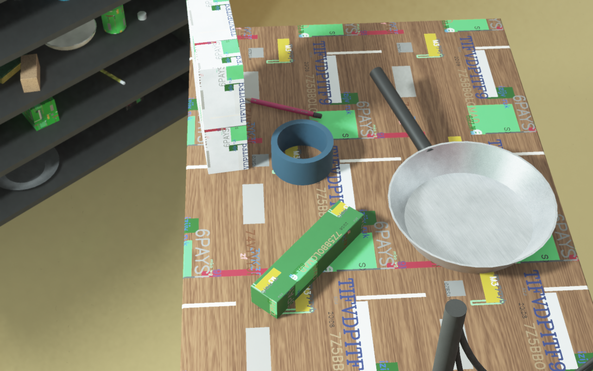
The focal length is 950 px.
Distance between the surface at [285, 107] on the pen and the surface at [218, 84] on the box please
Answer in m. about 0.24 m
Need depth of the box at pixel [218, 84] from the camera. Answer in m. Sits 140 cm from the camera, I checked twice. 1.4 m
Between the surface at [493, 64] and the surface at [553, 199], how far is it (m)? about 0.37 m
